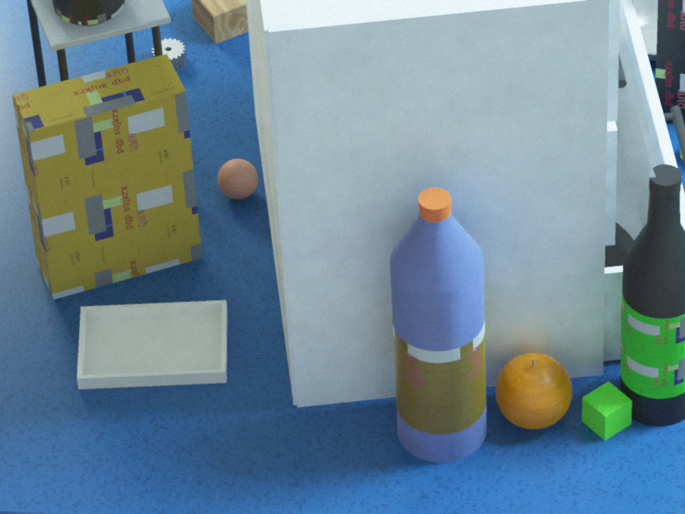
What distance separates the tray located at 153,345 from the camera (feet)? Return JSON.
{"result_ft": 11}
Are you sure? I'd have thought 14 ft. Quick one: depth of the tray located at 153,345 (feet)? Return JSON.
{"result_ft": 11}
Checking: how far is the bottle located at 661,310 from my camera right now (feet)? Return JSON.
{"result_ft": 10.2}
